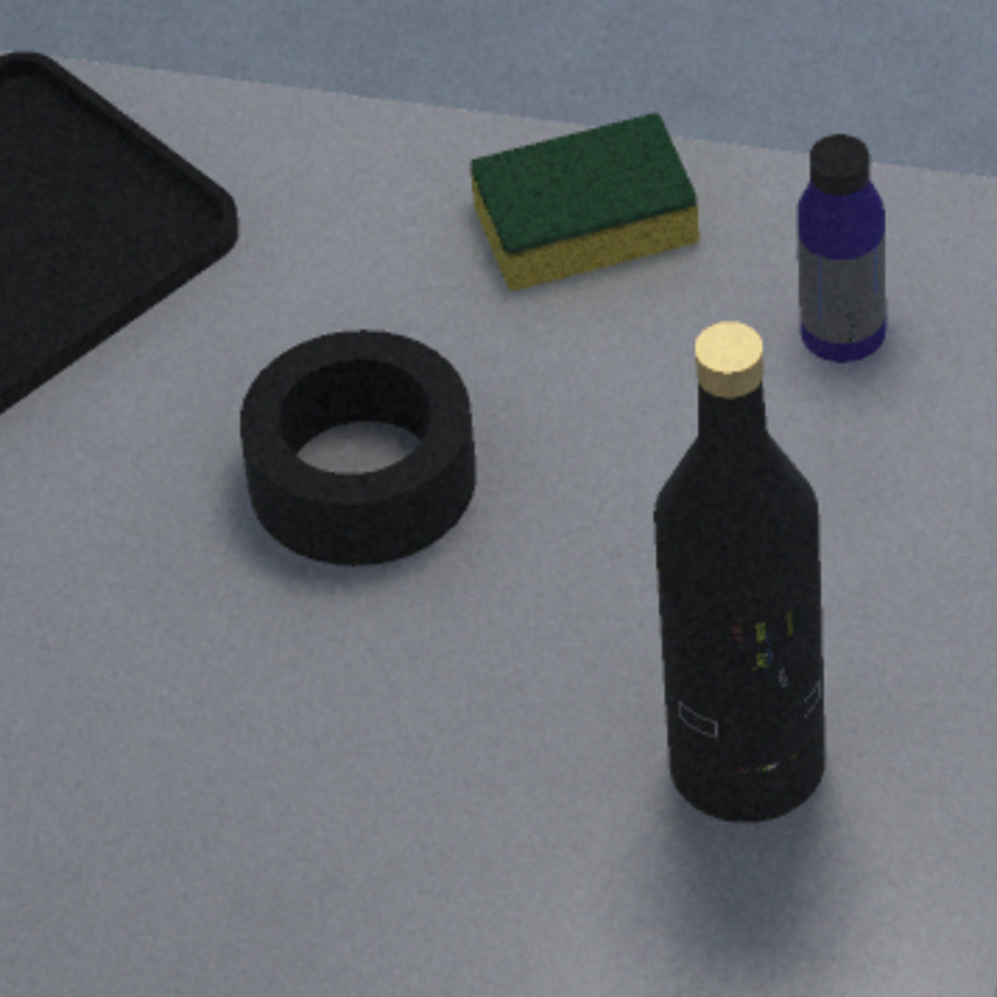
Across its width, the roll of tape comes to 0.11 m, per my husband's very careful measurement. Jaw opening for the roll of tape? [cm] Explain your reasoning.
Physical size ≈ 11.0 cm, as given
Answer: 11.0 cm
